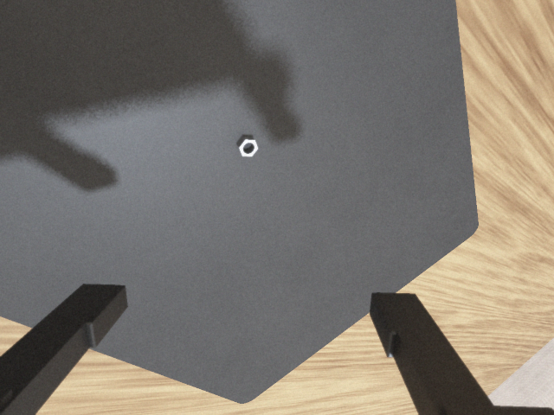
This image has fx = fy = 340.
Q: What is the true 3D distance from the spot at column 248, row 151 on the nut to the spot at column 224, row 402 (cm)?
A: 27.4cm.
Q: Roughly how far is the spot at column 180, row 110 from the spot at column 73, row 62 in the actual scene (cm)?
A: 4.6cm.
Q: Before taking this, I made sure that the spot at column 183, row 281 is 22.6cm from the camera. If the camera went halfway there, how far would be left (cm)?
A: 11.3cm.
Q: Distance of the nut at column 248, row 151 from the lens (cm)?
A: 18.8cm.
